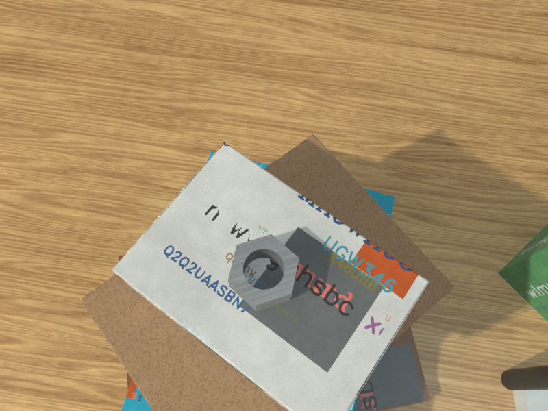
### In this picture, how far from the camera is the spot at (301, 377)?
Around 19.7 centimetres.

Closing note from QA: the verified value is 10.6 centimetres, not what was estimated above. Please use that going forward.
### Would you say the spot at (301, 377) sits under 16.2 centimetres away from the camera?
Yes.

